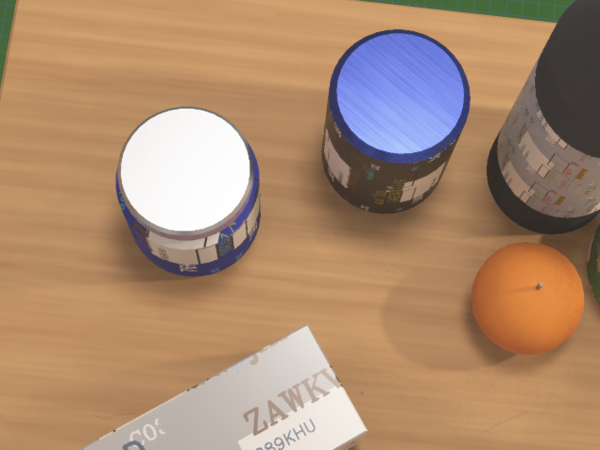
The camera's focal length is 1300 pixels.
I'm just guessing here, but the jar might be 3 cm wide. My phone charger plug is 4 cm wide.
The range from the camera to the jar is 67 cm.
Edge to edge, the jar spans 7 cm.
